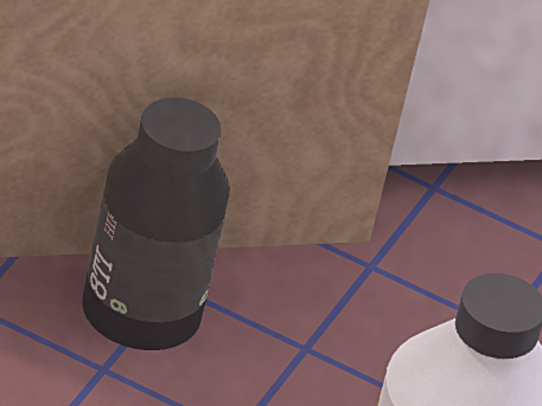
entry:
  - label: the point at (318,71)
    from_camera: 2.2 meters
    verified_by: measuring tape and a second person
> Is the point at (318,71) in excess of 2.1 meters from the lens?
Yes.
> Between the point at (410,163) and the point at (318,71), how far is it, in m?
About 0.1 meters.
